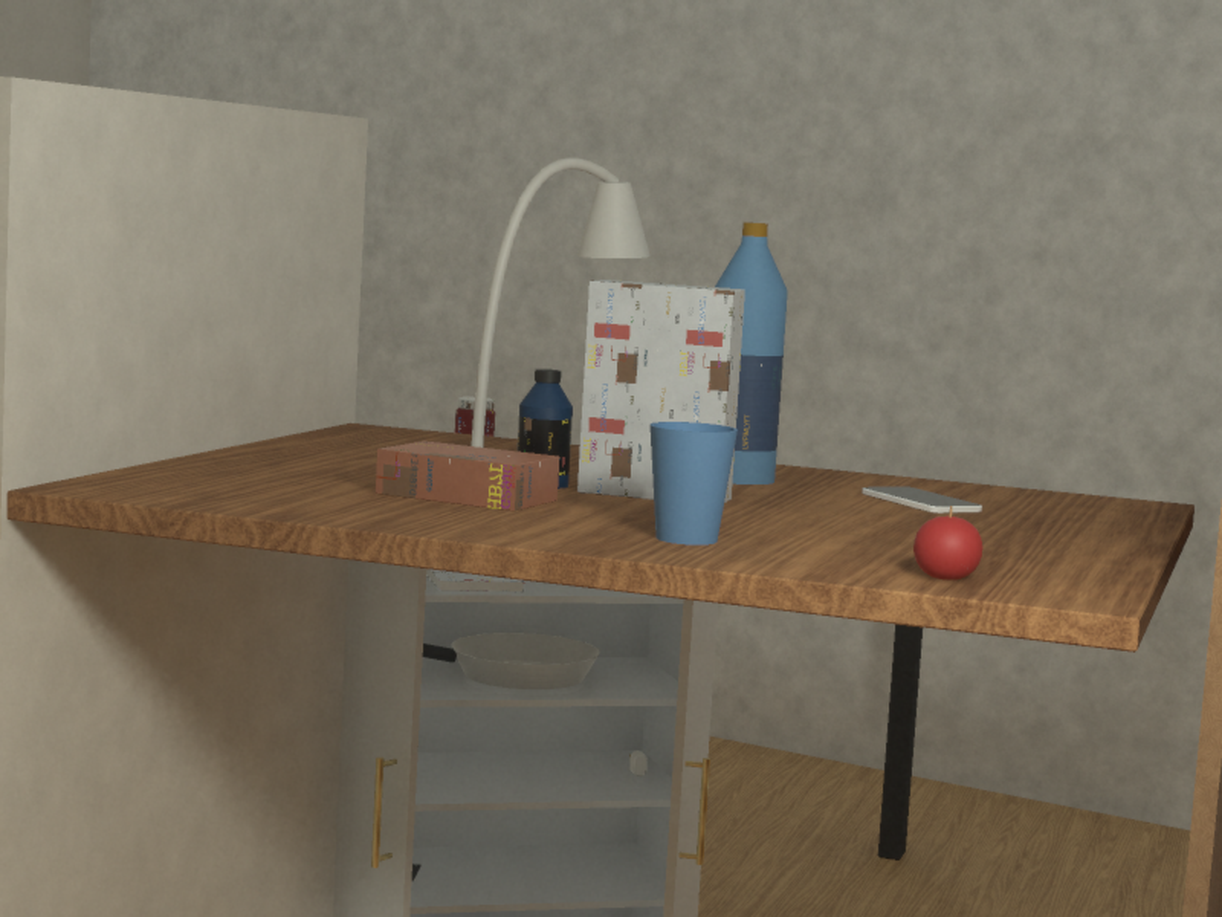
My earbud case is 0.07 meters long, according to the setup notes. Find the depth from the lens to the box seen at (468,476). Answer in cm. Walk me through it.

Actual size ≈ 19.4 cm
Edges: (377, 465), (556, 485)
Size in the image = √((556 − 377)² + (485 − 465)²) = 180 px
Focal length ≈ 2180 px
Depth = focal length × actual size / size in the image = 2180 × 19.4 / 180 = 235.0 cm
